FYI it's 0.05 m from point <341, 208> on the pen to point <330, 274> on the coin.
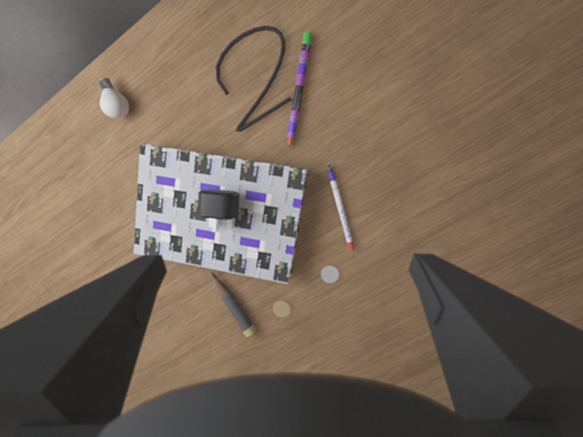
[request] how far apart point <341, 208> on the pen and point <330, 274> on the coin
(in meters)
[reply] 0.05
